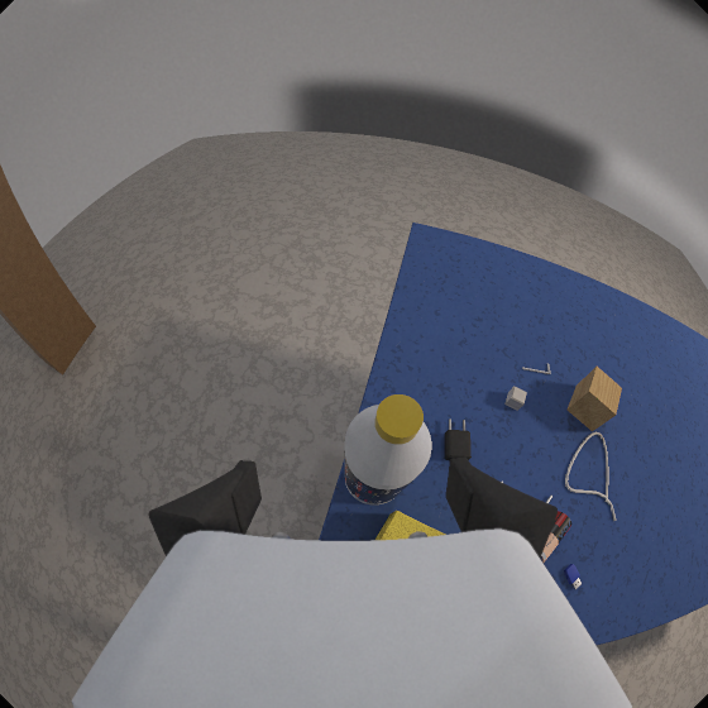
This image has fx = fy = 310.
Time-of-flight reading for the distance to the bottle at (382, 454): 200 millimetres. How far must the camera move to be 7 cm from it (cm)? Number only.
13

